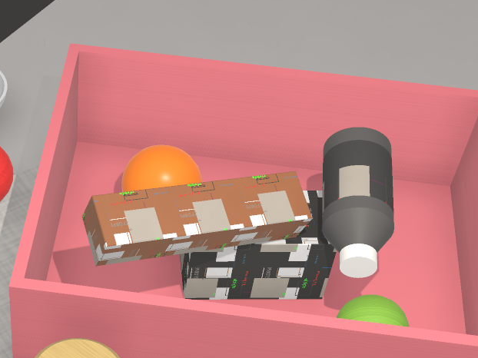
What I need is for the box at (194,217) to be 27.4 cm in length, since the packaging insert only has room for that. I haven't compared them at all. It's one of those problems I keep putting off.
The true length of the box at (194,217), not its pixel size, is 18.7 cm.
